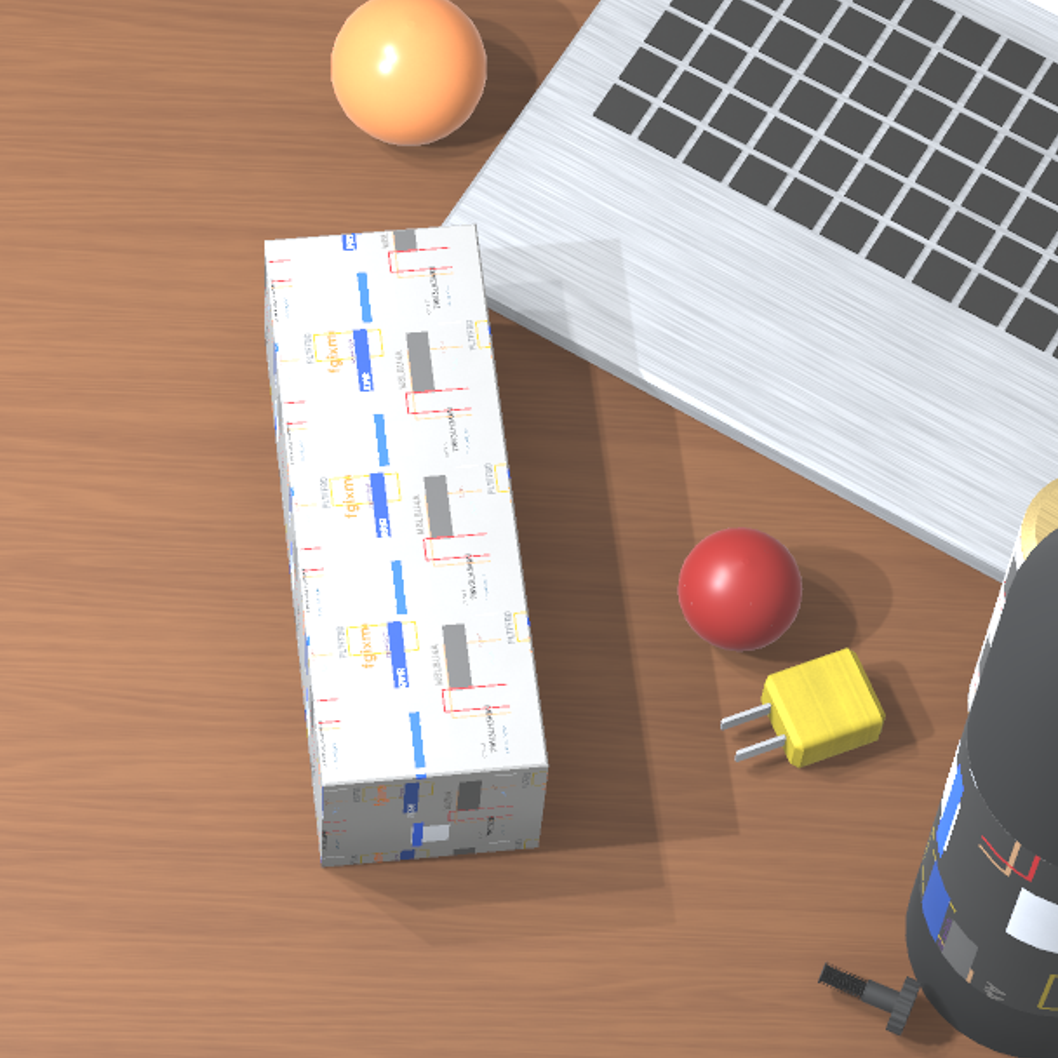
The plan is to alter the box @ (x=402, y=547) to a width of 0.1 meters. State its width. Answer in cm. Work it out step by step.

Distance from the camera: about 149.8 cm
Opposite edges: (289, 556), (516, 531)
Size in the image = sqrt((516 - 289)^2 + (556 - 531)^2) = 228 px
Focal length: about 4490 px
Physical size = distance from the camera * size in the image / focal length = 149.8 * 228 / 4490 = 7.6 cm
